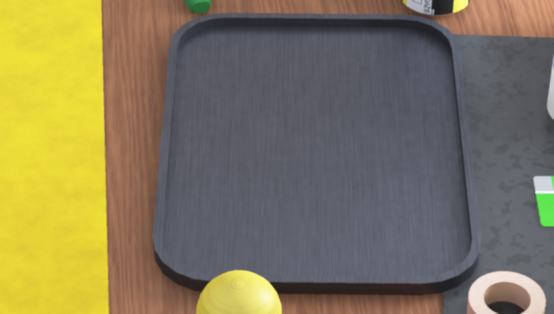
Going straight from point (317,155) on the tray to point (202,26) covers 0.2 m.
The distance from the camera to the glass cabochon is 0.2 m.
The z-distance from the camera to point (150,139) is 1.4 m.
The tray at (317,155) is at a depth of 1.3 m.
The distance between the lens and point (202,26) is 1.5 m.
